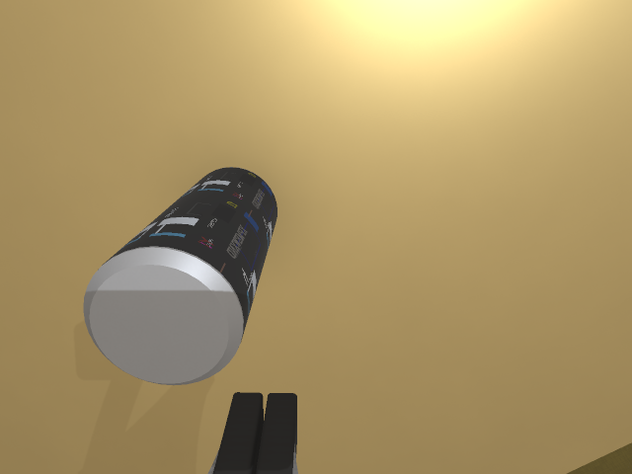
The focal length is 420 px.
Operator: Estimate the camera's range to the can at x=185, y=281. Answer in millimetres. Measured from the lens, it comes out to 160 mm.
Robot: 160 mm
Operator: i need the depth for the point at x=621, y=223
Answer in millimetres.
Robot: 324 mm
